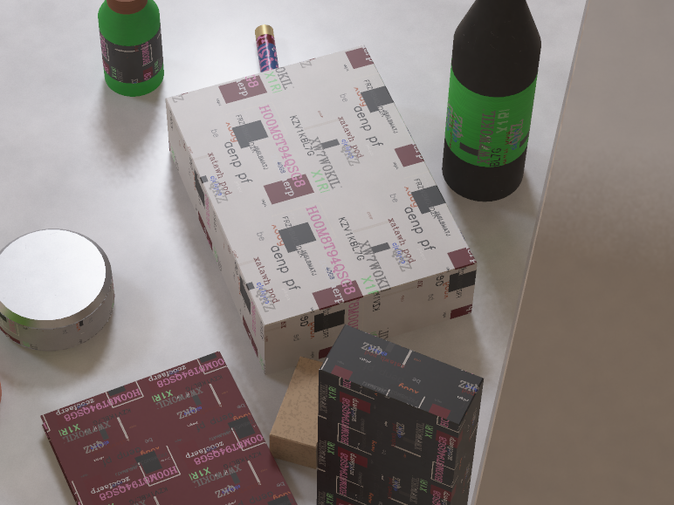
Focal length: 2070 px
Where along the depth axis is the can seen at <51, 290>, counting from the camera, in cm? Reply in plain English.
The depth is 141 cm.

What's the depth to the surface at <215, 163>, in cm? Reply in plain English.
144 cm from the camera.

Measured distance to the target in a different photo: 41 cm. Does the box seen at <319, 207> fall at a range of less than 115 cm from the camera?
No.

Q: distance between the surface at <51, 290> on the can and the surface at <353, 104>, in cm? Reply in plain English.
That's roughly 25 cm.

